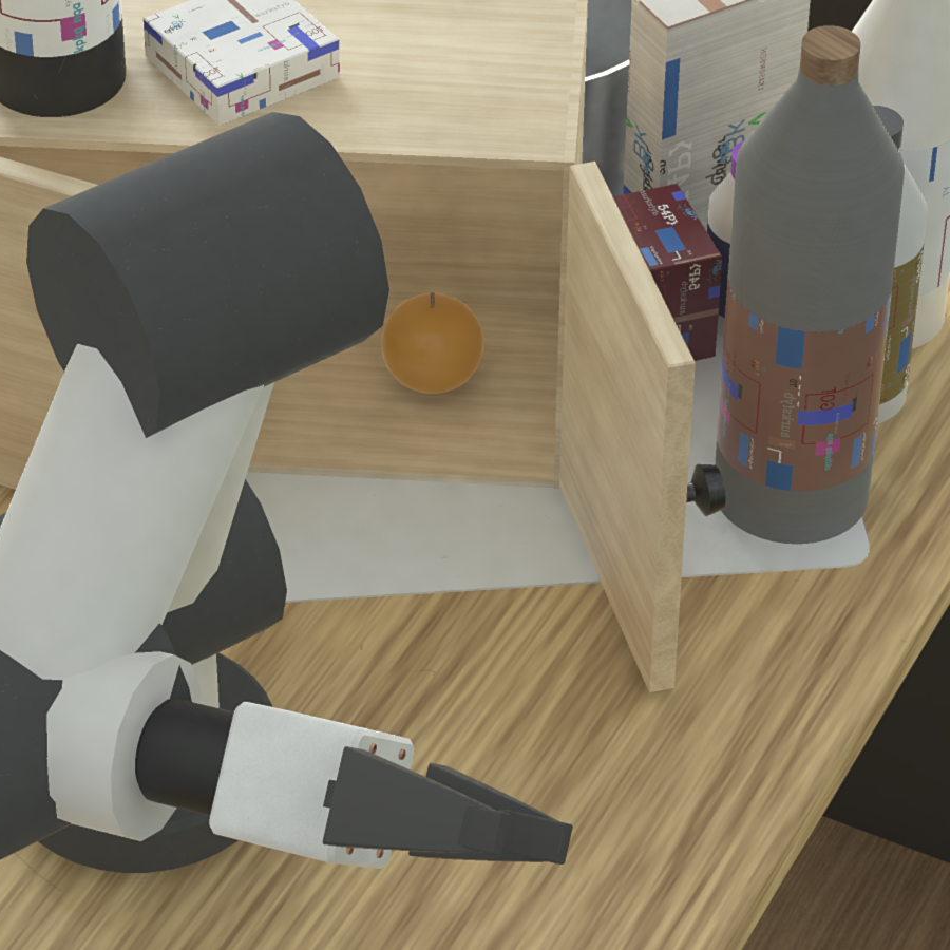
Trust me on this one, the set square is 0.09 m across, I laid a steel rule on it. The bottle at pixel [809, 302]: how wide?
Somewhere near 0.09 m.

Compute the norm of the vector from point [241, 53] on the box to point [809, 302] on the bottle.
Looks like 0.33 m.

